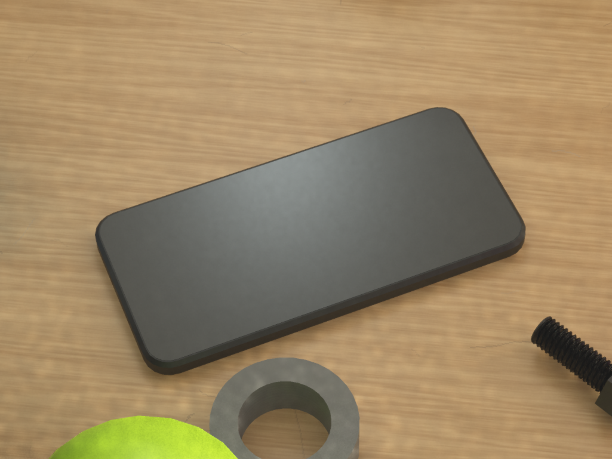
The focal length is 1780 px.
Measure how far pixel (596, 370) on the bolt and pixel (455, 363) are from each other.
0.051 m.
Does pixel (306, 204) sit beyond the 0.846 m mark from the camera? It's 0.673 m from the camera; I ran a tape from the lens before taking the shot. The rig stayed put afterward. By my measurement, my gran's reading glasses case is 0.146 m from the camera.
No.
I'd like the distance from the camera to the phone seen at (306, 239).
0.664 m.
